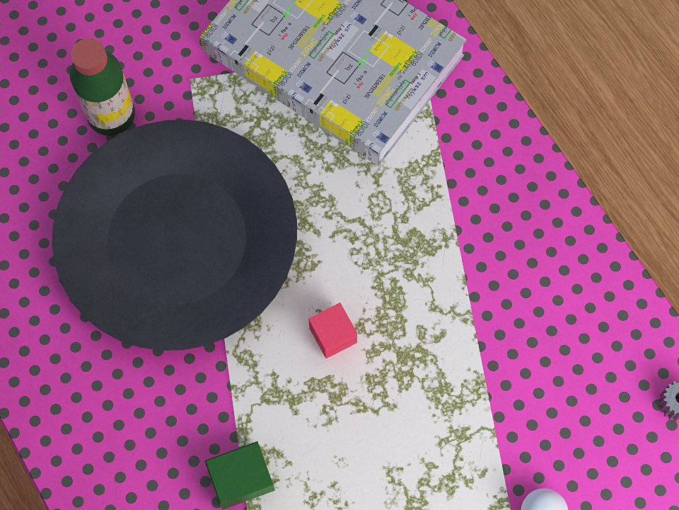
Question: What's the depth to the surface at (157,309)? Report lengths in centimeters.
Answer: 127.1 cm.

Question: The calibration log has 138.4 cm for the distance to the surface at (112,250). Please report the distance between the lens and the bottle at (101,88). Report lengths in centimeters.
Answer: 134 cm.

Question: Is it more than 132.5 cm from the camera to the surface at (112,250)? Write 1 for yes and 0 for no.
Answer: 1

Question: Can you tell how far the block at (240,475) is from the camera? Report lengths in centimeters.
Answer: 128.1 cm.

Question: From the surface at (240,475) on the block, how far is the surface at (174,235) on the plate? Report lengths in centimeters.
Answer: 25.7 cm.

